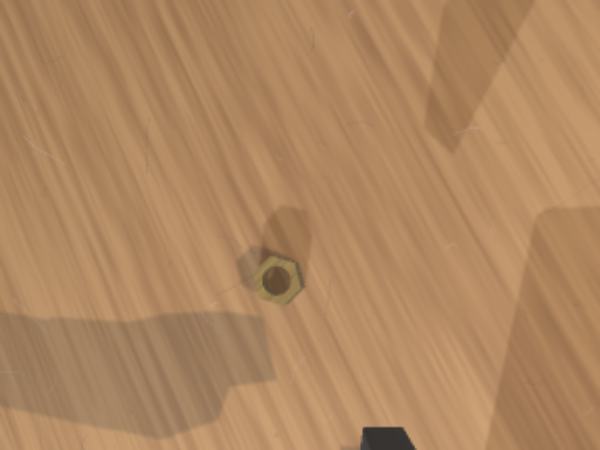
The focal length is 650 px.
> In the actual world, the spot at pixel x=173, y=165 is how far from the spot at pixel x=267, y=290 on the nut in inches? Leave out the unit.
1.5
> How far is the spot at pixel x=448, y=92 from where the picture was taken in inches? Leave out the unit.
5.6
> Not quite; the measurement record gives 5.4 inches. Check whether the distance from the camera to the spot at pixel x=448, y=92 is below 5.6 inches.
Yes
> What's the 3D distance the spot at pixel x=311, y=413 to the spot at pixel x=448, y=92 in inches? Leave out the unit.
2.8
